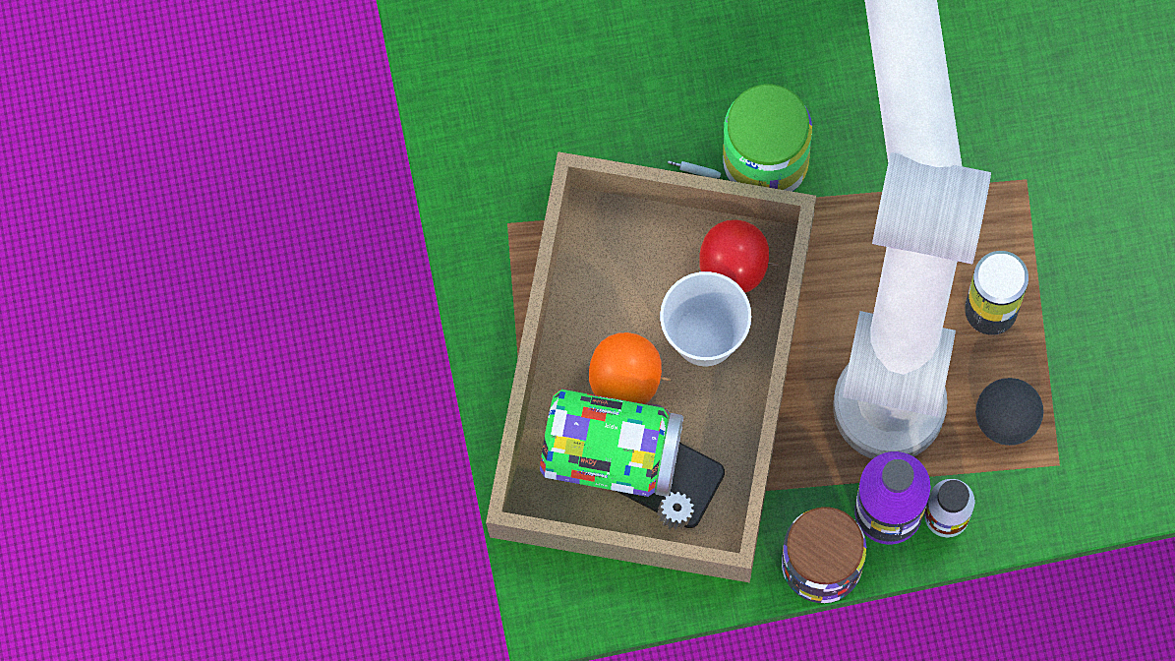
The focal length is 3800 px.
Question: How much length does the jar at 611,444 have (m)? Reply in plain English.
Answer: The span of the jar at 611,444 along its longest direction is 0.13 metres.

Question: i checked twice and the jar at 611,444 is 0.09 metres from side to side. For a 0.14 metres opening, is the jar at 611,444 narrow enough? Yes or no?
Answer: yes

